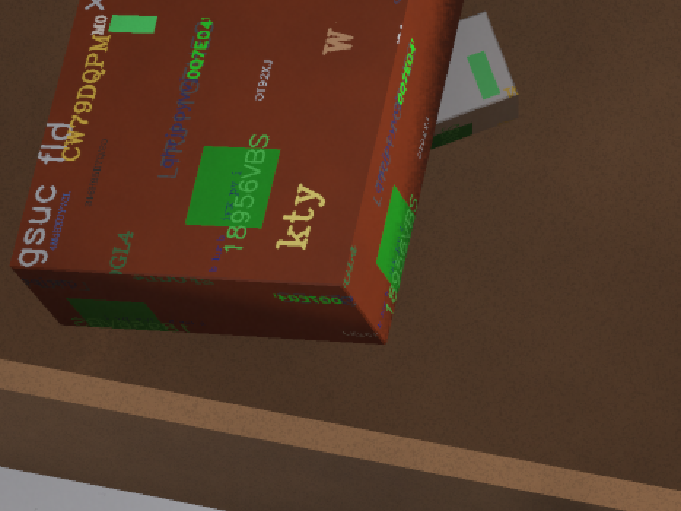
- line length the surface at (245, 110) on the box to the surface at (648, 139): 0.2 metres
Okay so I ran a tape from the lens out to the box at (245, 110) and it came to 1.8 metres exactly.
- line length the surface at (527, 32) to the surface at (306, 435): 0.3 metres
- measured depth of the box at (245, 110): 1.8 metres
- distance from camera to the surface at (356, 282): 1.8 metres
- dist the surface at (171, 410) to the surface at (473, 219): 0.2 metres
